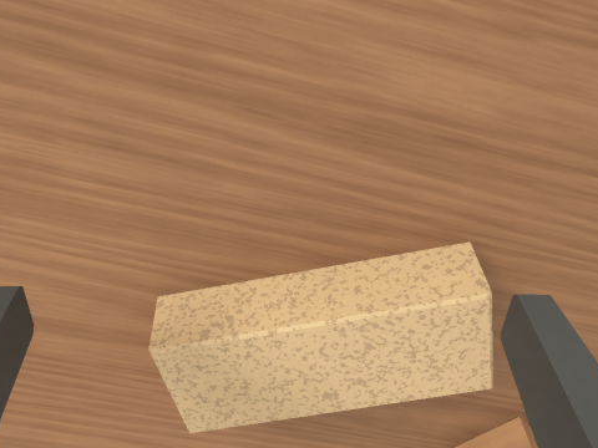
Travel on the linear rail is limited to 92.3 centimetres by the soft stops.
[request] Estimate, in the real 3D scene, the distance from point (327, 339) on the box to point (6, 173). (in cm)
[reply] Roughly 8.6 centimetres.
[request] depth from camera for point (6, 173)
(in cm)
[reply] 14.6 centimetres or so.
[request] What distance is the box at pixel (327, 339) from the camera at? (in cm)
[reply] Close to 15.6 centimetres.
